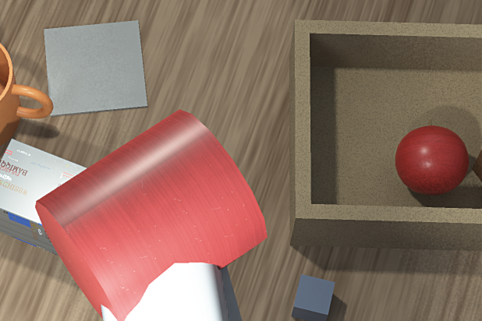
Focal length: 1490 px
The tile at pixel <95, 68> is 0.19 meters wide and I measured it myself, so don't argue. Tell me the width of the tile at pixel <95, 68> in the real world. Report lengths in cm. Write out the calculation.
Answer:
Actual span ≈ 19.0 cm (your figure)
There's nothing to calculate: the width is 19.0 cm.
